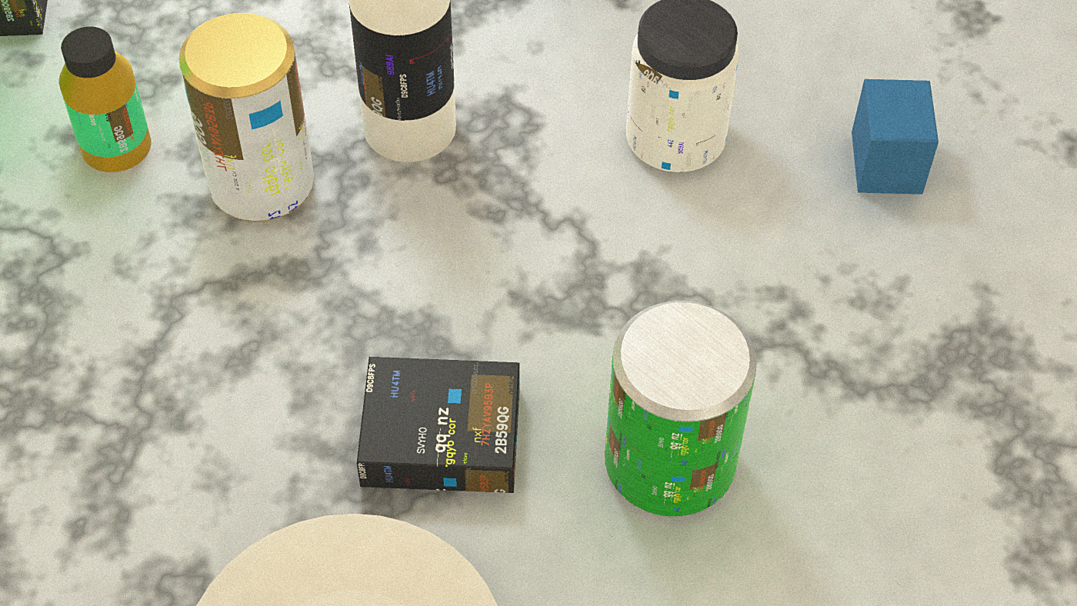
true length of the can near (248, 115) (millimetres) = 131
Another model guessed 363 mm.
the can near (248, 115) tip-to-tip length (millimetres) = 131
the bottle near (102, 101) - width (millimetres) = 44
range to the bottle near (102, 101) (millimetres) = 1036
